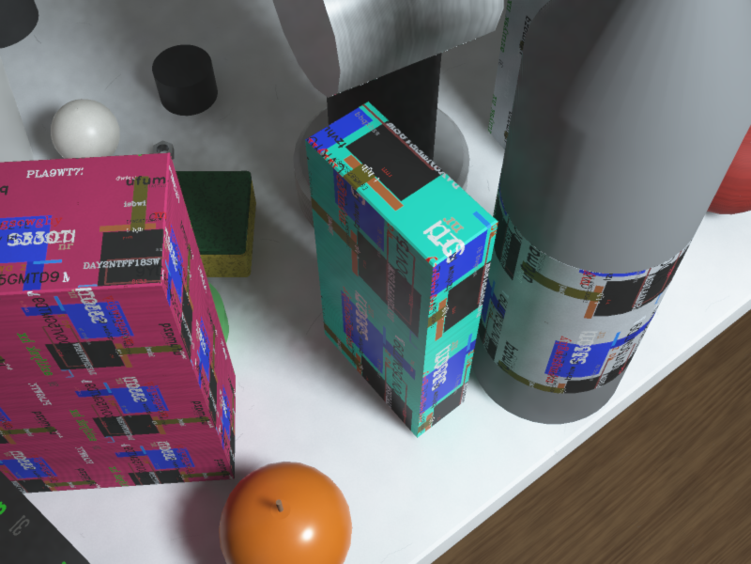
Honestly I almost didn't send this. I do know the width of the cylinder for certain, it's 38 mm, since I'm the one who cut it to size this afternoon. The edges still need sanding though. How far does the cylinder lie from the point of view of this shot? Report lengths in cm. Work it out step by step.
Real size ≈ 3.8 cm, as given
Edges: (157, 87), (213, 73)
Size in the image = √((213 − 157)² + (87 − 73)²) = 58 px
Focal length ≈ 920 px
Depth = focal length × real size ÷ size in the image = 920 × 3.8 ÷ 58 = 60.3 cm
